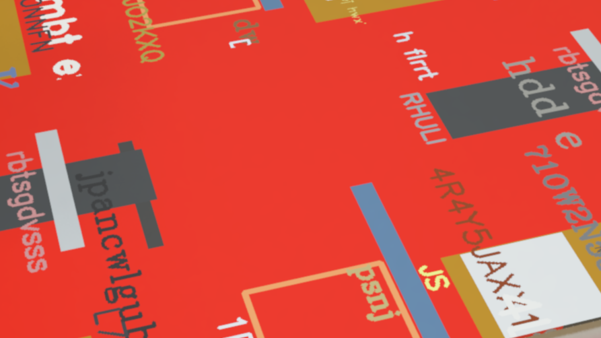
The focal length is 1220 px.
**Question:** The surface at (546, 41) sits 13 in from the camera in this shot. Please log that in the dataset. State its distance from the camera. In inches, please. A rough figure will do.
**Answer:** 13 in

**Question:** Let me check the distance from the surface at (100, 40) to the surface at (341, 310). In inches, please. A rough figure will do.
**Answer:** 4 in

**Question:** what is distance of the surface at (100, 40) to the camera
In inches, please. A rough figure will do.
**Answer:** 13 in

